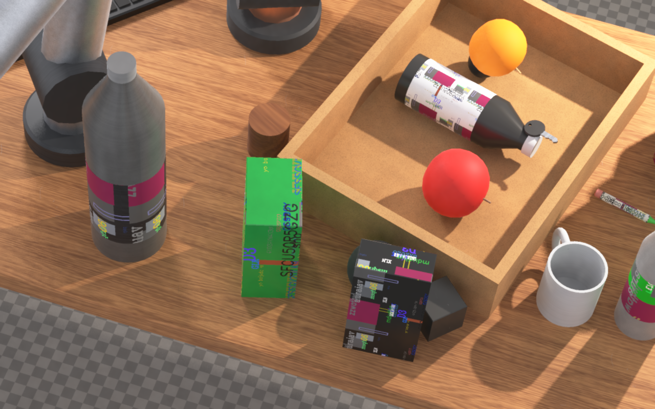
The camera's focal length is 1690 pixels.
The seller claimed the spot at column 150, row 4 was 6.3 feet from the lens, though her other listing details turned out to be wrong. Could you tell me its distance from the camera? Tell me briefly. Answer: About 7.1 feet from the camera.
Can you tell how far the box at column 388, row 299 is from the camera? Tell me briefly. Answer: It's 6 feet away.
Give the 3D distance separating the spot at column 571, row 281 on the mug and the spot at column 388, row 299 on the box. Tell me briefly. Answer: approx 0.9 feet
